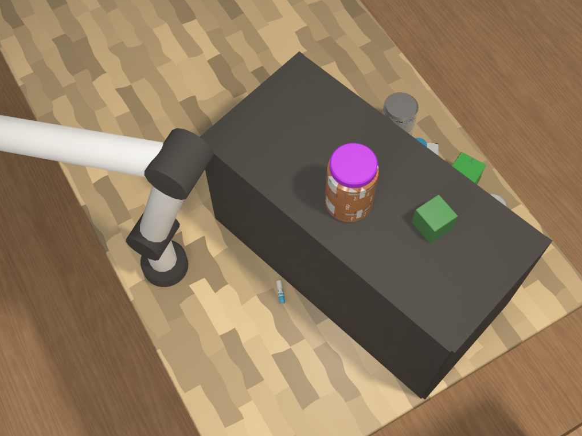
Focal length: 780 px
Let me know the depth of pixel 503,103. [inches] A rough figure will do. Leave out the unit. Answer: 102
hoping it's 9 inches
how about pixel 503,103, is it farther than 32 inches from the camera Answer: yep
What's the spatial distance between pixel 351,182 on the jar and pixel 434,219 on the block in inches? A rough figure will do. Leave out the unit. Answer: 6
